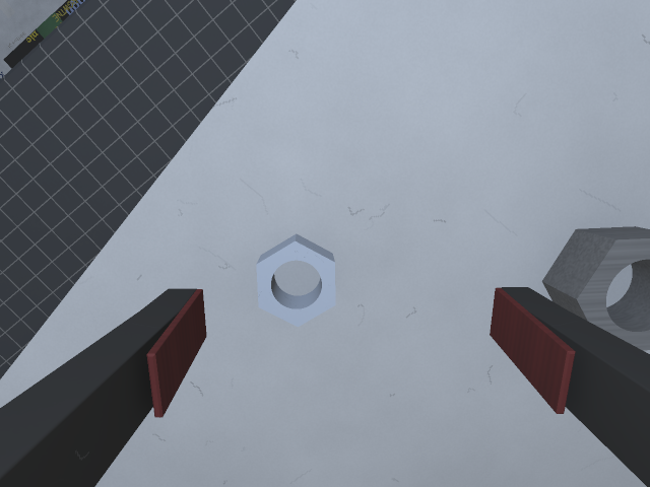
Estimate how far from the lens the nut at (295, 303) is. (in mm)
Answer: 141mm.
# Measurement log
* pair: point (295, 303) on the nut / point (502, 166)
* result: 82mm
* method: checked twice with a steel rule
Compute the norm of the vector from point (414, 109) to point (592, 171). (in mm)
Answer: 64mm.
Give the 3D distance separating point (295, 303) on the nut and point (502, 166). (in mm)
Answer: 82mm.
